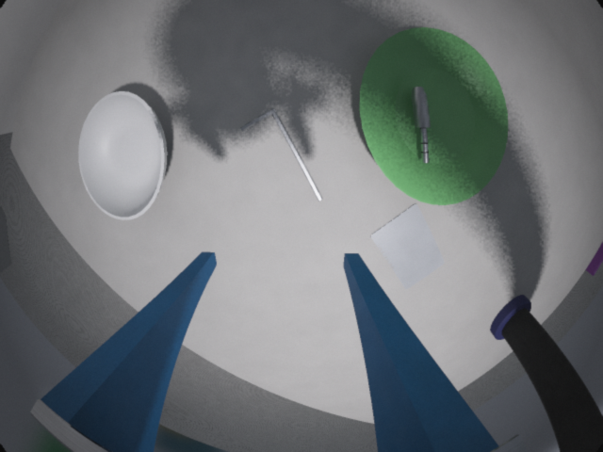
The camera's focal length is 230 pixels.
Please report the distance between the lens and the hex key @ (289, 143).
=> 6.9 inches
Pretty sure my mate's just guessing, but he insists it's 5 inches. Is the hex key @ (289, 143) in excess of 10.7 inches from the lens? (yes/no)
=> No
